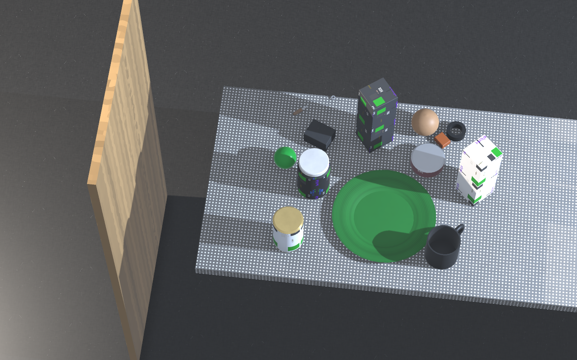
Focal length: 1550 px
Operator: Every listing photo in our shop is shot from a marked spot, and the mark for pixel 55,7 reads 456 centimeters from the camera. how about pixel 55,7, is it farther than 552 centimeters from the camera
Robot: nope
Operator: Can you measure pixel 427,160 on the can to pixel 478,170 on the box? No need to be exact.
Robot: 19 centimeters
